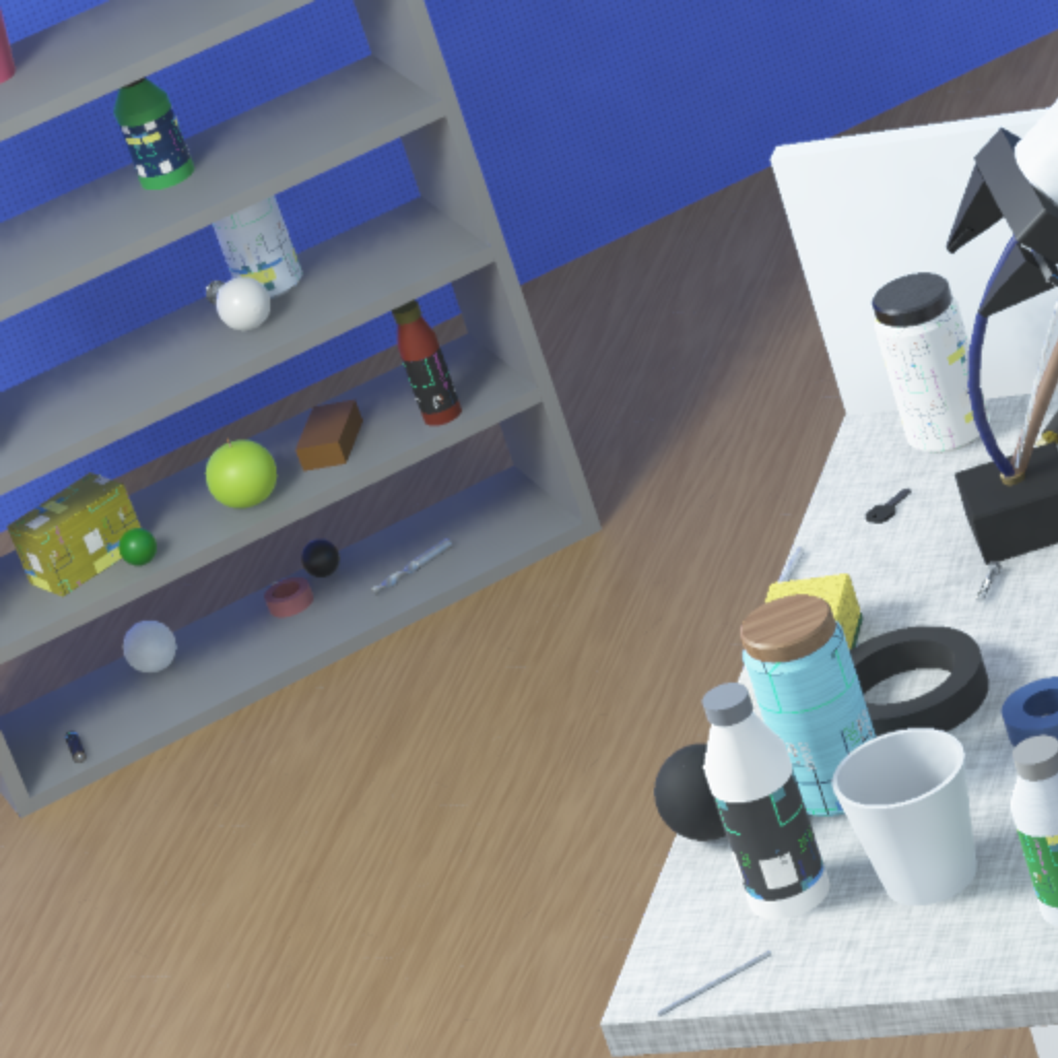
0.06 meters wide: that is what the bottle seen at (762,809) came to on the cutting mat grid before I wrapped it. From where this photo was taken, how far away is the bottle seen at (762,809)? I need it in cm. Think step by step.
Actual size ≈ 6.0 cm (given)
Edge pixels: (721, 812), (797, 787)
Apparent size = sqrt((797 - 721)^2 + (812 - 787)^2) = 80 px
Focal length ≈ 4420 px
Depth = focal length * actual size / apparent size = 4420 * 6.0 / 80 = 331.5 cm
